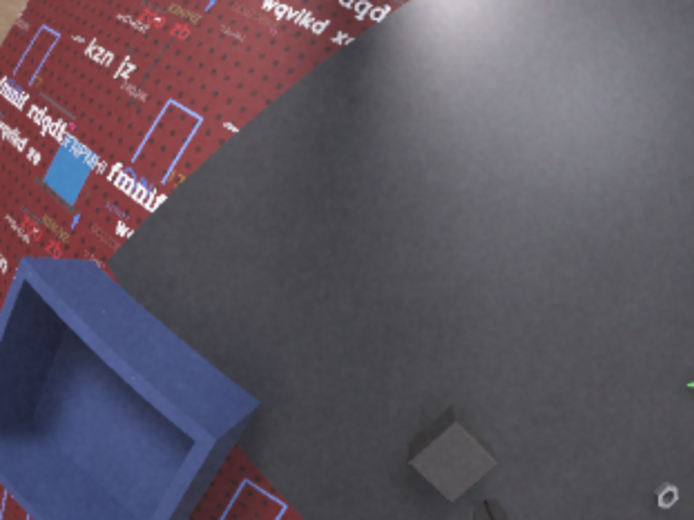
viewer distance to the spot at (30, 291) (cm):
20
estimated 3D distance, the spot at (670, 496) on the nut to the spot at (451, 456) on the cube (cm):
14.1
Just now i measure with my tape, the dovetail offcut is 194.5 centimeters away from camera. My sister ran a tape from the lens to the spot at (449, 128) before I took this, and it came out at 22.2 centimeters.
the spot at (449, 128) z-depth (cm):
22.2
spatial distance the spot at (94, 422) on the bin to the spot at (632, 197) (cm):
32.7
